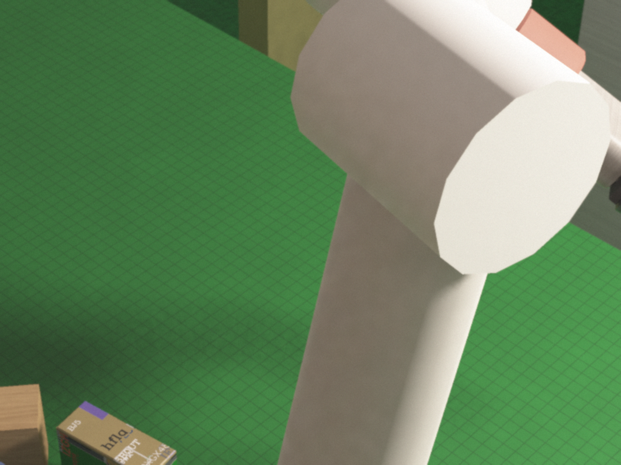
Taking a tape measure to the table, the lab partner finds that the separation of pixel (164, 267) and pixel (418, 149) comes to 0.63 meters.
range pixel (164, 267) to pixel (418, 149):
0.63 meters
